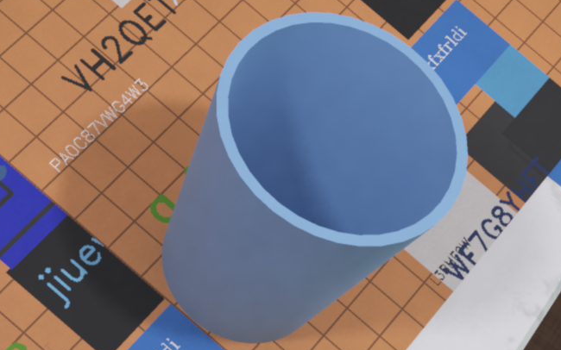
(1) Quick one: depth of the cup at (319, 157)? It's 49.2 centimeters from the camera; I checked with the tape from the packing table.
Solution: 49.2 centimeters
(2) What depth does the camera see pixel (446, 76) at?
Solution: 55.2 centimeters
